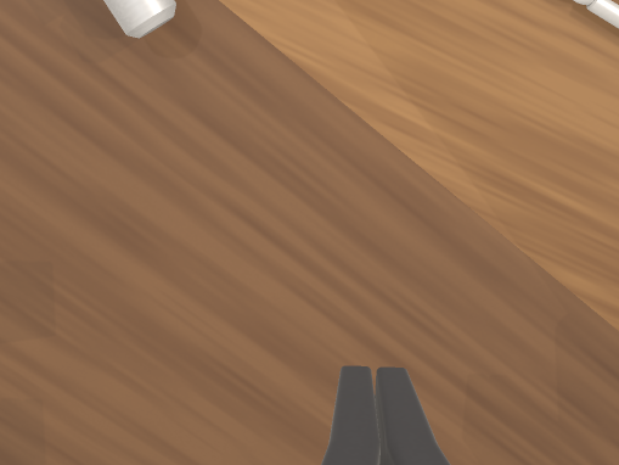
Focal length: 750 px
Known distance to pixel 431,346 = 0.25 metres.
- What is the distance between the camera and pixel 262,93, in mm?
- approx. 224 mm
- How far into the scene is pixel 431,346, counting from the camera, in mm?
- 250 mm
